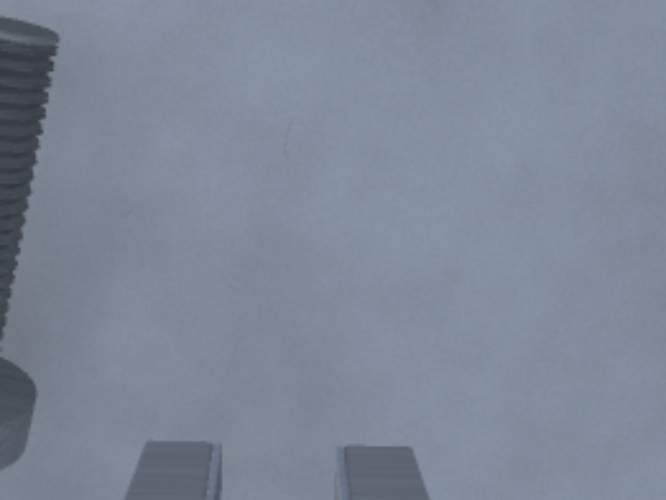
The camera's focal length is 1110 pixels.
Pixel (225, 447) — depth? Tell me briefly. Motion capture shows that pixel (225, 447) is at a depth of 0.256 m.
0.256 m, going by the figure you gave.
